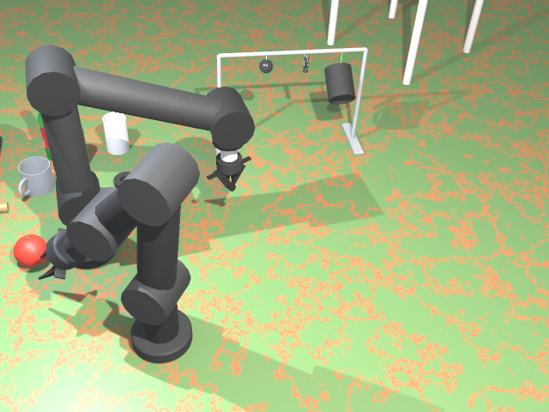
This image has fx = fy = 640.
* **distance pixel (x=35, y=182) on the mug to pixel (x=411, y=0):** 6 feet
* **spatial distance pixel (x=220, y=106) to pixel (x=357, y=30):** 4 feet
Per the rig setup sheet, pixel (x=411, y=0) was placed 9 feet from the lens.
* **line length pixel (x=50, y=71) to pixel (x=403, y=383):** 3 feet
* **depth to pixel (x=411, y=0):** 9 feet
